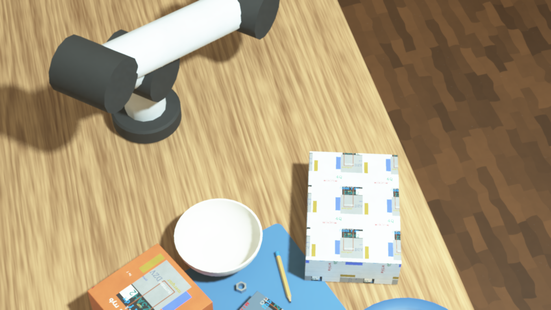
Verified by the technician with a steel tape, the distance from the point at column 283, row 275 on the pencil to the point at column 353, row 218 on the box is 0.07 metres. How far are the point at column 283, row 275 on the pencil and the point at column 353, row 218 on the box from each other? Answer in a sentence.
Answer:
Taking depth into account, the point at column 283, row 275 on the pencil and the point at column 353, row 218 on the box are 0.07 metres apart.
